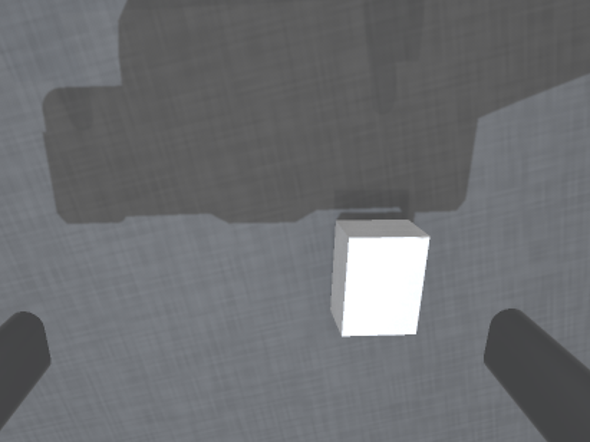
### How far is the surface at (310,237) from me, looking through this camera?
Approximately 196 mm

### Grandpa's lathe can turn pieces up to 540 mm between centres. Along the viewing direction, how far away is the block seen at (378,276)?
Approximately 179 mm

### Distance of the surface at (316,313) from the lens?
Approximately 208 mm

